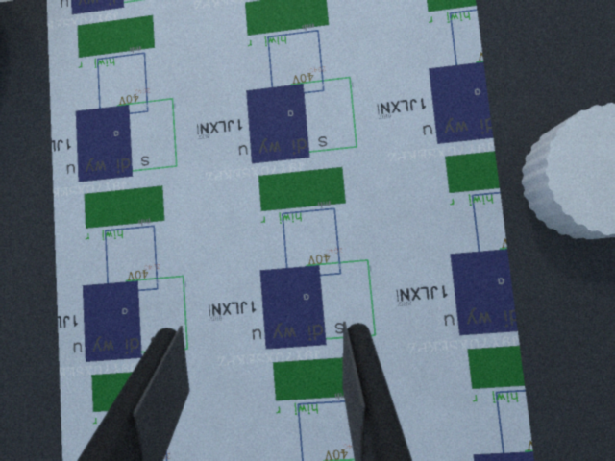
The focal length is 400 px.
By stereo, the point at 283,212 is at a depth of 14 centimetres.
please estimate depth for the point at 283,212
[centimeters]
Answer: 14
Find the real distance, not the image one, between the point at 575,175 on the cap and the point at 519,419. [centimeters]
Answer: 7.8
